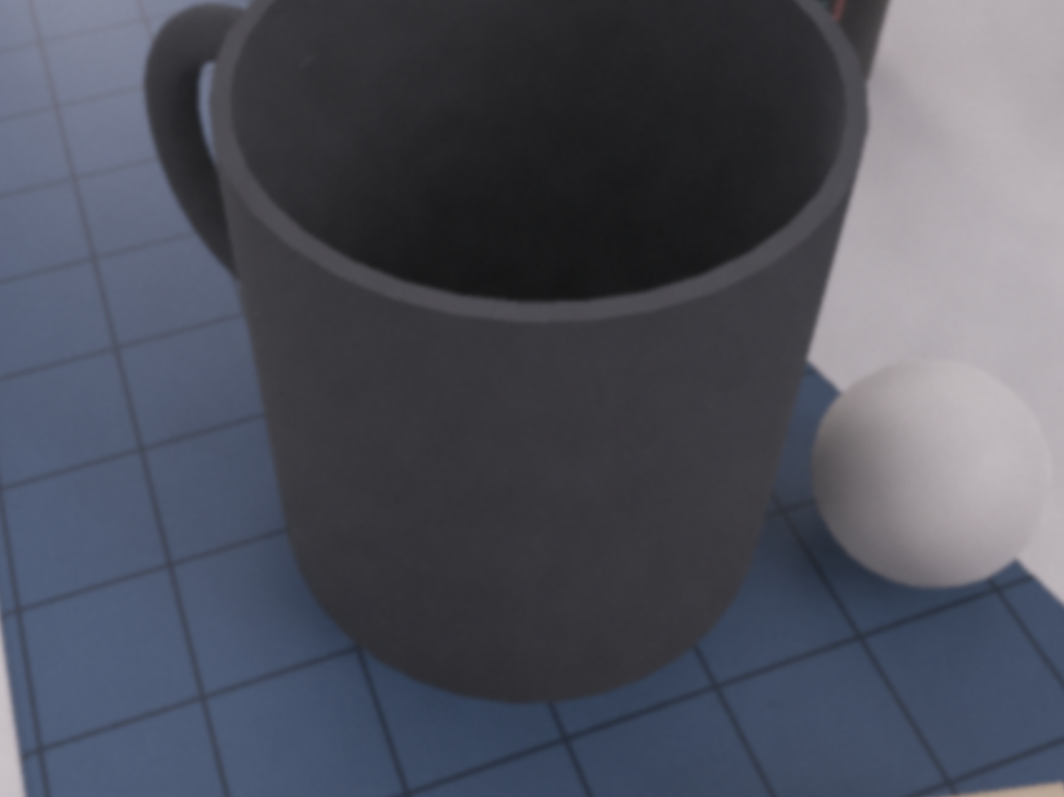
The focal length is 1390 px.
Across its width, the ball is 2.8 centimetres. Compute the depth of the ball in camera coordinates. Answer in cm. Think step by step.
True span ≈ 2.8 cm (given)
Edges: (847, 389), (1014, 556)
Span in pixels = √((1014 - 847)² + (556 - 389)²) = 236 px
Distance from the camera = focal length × true span / span in pixels = 1390 × 2.8 / 236 = 16.5 cm
